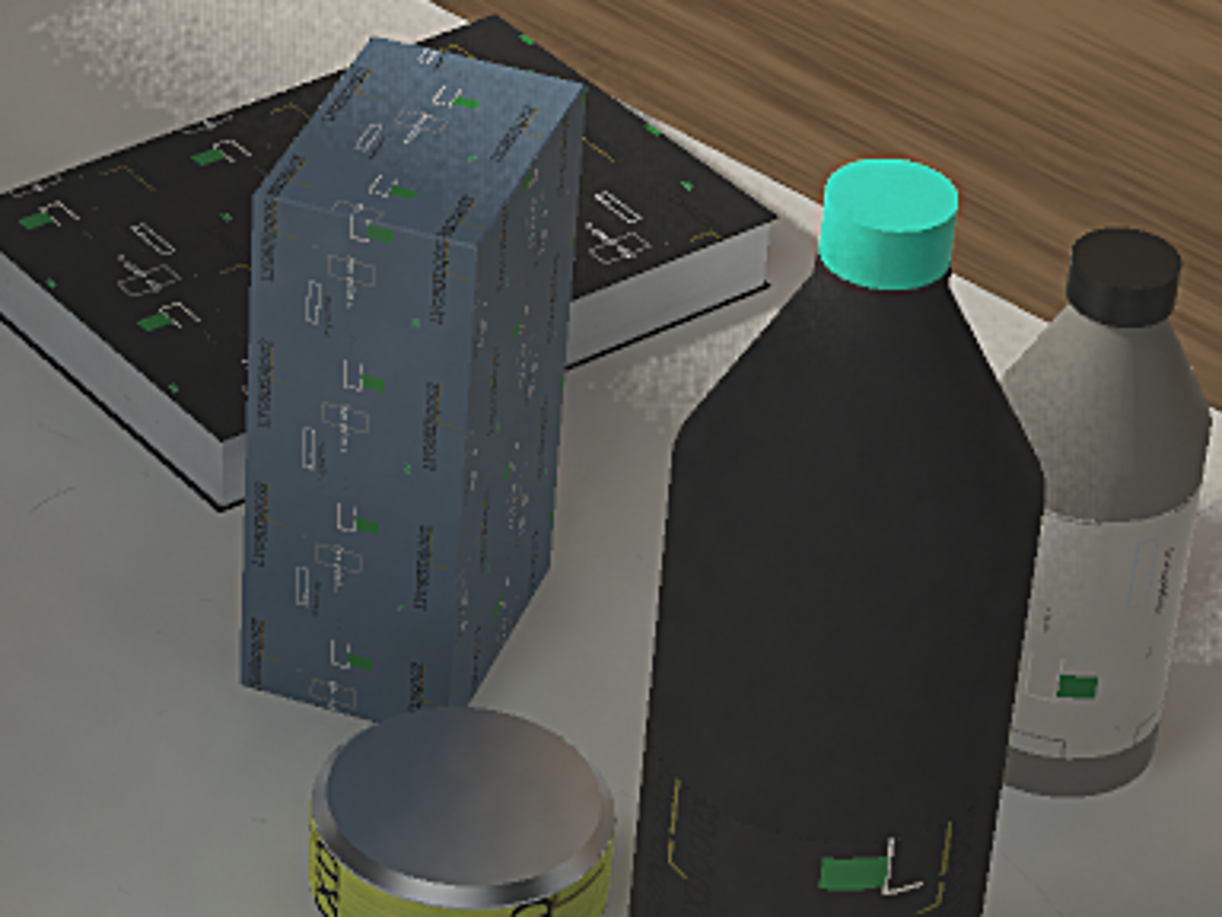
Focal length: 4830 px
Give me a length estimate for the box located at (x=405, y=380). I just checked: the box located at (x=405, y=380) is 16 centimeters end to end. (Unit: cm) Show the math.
True span = 16.0 cm (given)
So the length is 16.0 cm.
